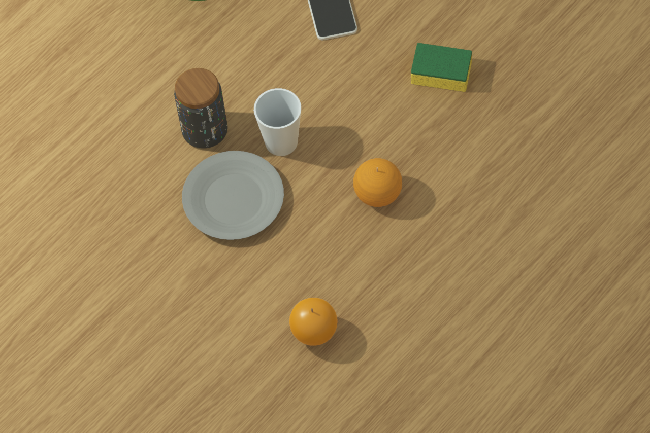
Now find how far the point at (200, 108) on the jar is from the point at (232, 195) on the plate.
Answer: around 0.16 m
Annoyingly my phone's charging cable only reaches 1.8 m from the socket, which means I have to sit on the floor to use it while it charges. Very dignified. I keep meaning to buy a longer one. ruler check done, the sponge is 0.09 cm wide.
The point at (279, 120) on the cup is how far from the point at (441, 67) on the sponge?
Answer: around 0.28 m
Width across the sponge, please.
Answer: About 0.09 m, going by the photo. Is 0.09 cm a typo?
